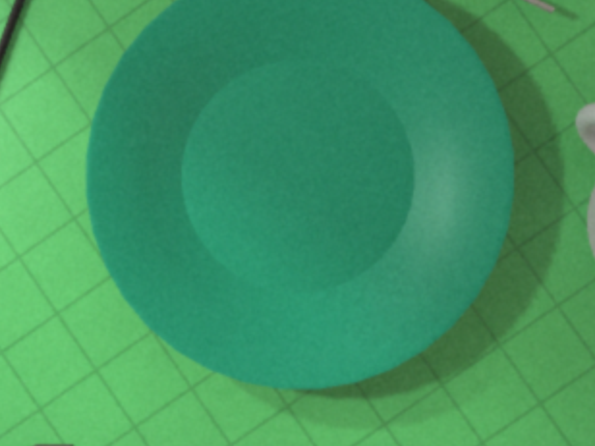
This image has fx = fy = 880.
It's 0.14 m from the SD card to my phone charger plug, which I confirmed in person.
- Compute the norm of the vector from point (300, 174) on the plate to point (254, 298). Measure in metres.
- 0.07 m
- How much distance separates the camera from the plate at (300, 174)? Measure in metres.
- 0.44 m
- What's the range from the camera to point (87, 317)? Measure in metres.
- 0.45 m
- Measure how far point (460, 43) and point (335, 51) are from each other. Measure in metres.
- 0.06 m
